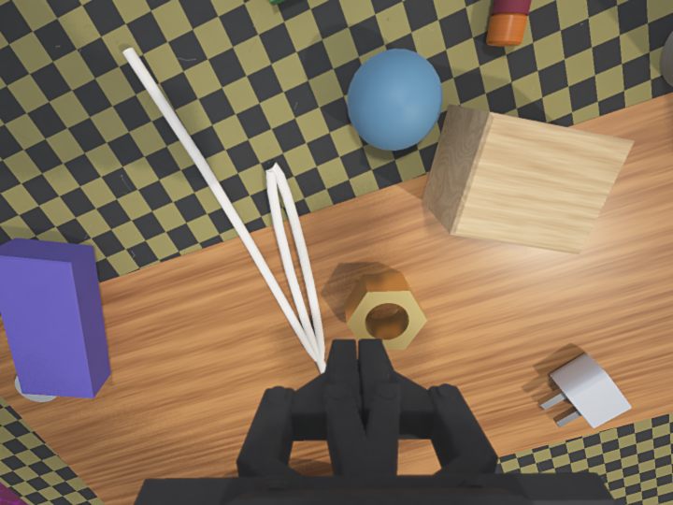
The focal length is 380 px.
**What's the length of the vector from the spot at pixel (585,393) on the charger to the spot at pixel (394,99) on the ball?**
roughly 21.5 centimeters

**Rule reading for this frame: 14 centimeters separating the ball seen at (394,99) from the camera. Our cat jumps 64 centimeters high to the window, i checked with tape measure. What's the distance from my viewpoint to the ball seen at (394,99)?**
14 centimeters

